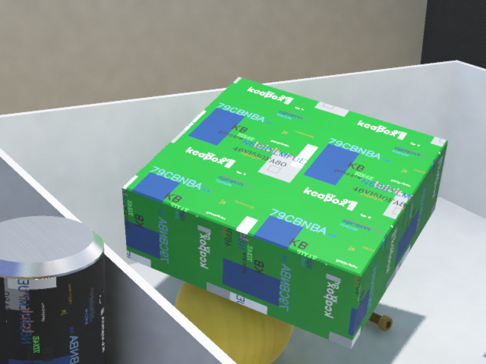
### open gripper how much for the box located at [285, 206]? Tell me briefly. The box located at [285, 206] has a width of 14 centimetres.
14 centimetres wide.

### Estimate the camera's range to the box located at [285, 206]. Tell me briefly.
Depth: 45.2 centimetres.

